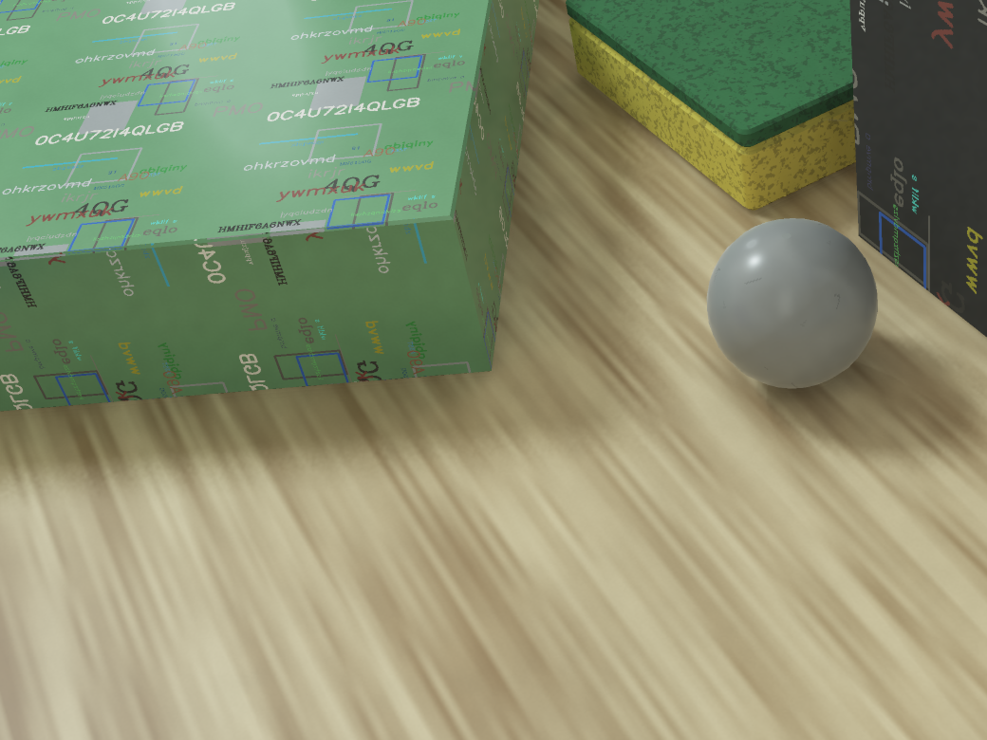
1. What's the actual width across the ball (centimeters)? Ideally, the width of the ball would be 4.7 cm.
I'd say 4.2 cm.
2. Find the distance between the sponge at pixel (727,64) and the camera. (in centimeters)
Somewhere near 46 cm.
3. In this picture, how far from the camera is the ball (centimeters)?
It's roughly 36.4 cm from the lens.
